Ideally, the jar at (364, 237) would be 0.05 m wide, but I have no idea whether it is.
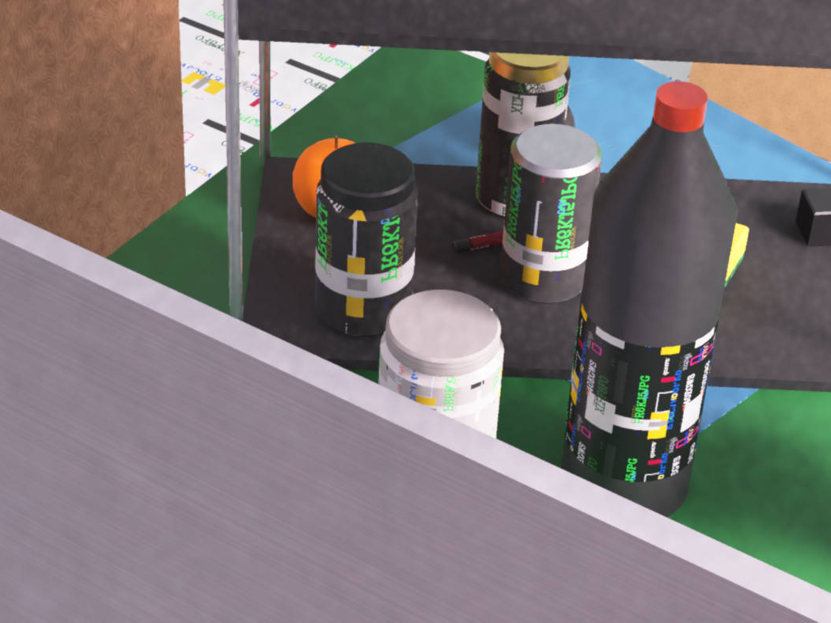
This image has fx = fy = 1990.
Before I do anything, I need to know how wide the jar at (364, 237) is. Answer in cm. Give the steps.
Distance ~ 140.4 cm
Endpoints: (316, 238), (415, 240)
Apparent size = sqrt((415 - 316)**2 + (240 - 238)**2) = 99 px
Physical size = distance * apparent size / focal length = 140.4 * 99 / 1990 = 7.0 cm
